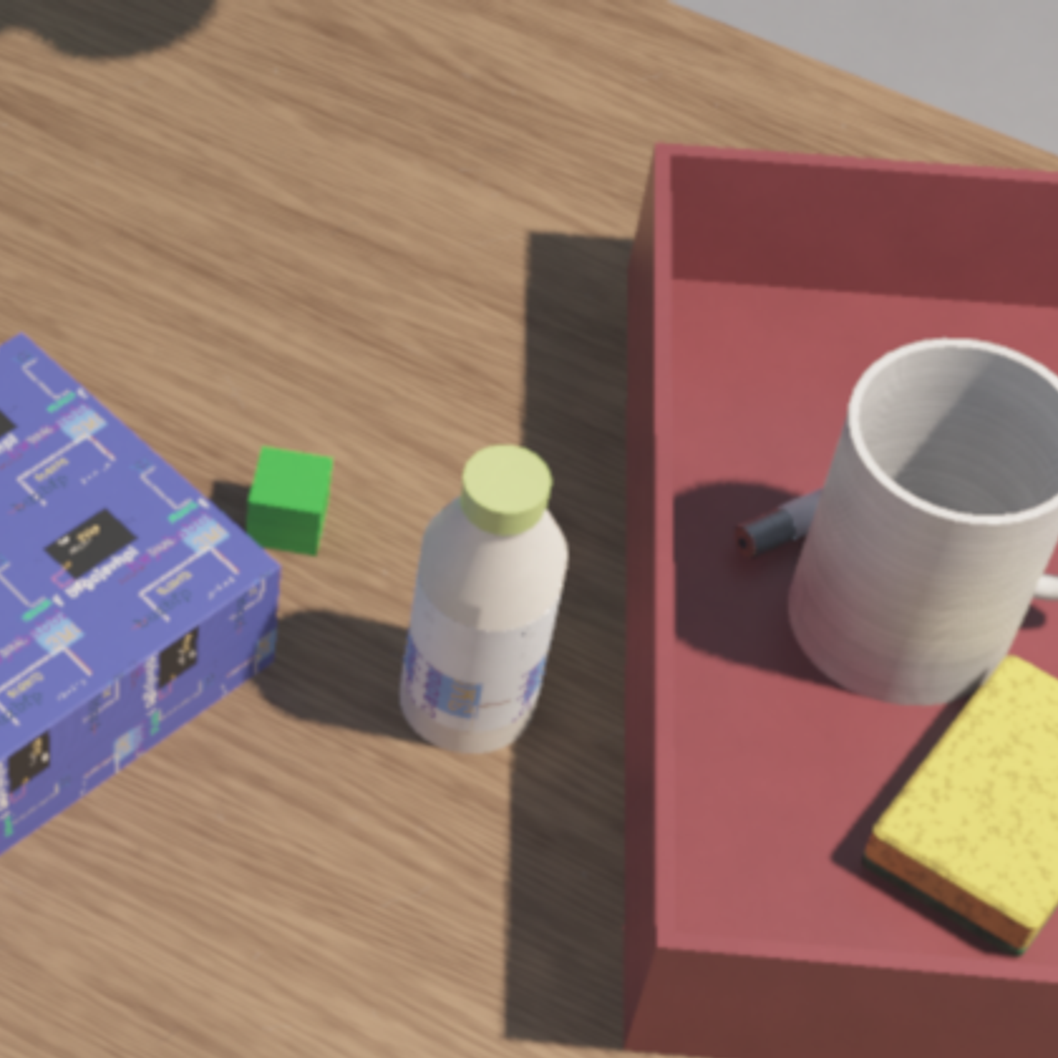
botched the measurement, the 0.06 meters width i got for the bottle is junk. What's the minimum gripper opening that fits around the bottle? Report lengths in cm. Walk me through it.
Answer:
Distance from the camera ≈ 102.9 cm
Edges: (415, 584), (556, 614)
Size in the image = √((556 − 415)² + (614 − 584)²) = 144 px
Focal length ≈ 2860 px
Real size = distance from the camera × size in the image / focal length = 102.9 × 144 / 2860 = 5.2 cm
